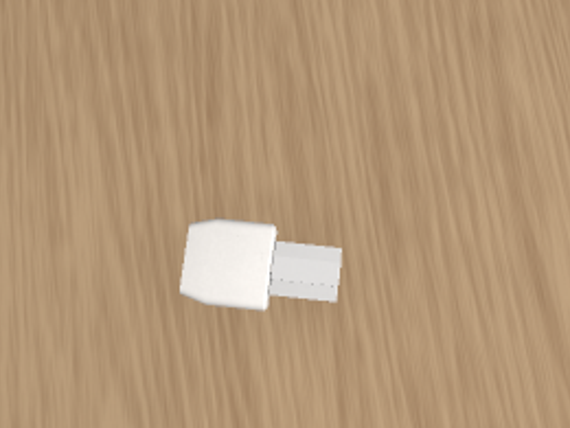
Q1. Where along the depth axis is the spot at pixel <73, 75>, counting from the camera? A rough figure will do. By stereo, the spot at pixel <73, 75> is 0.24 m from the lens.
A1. The depth is 0.24 m.

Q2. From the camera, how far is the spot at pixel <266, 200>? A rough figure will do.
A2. 0.24 m from the camera.

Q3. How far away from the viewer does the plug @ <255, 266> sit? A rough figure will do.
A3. That's 0.22 m.

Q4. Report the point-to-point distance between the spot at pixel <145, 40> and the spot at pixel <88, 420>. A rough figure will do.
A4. Straight line: 0.11 m.

